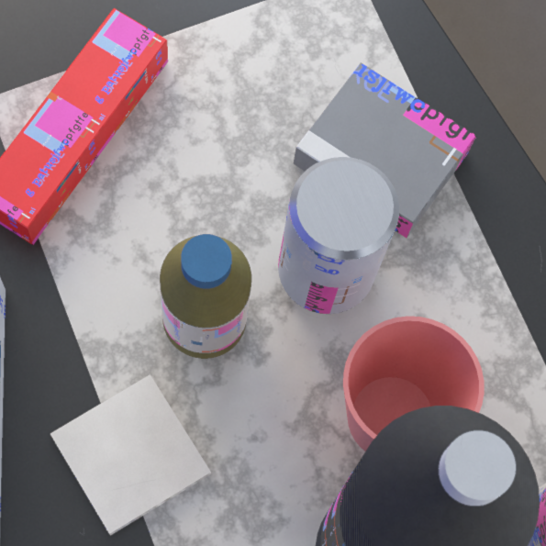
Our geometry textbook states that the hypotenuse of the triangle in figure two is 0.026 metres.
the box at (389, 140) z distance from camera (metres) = 0.938
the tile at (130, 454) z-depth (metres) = 0.901
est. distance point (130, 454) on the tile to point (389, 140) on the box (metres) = 0.275
